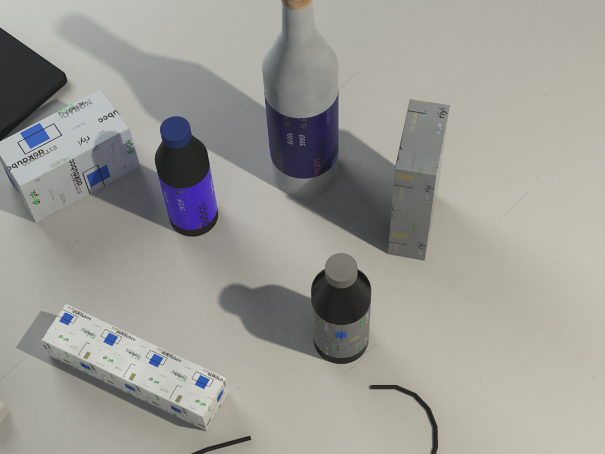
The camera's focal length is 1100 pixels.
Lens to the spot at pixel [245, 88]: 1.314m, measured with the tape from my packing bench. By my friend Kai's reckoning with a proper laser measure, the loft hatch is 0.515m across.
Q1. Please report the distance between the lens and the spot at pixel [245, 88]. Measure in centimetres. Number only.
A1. 131.4

